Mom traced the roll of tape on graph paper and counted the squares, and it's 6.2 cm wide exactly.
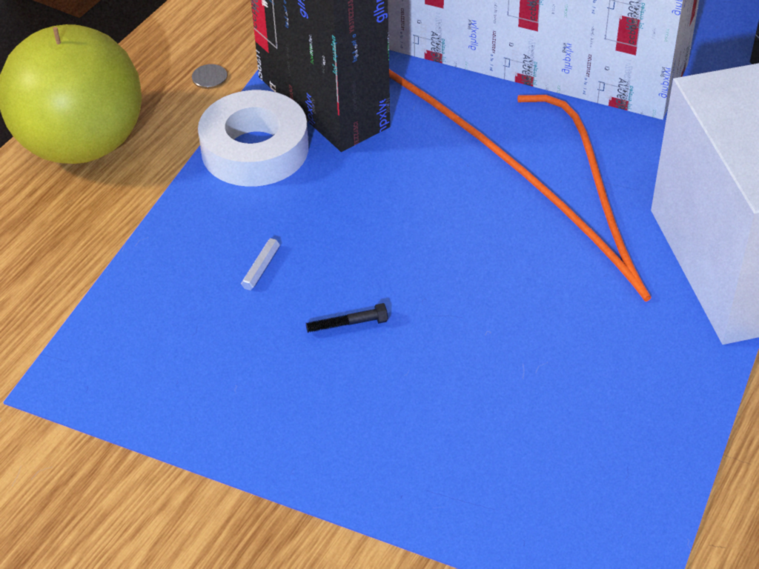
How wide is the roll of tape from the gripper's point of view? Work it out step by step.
Actual span ≈ 6.2 cm (as stated)
There's nothing to calculate: the width is 6.2 cm.
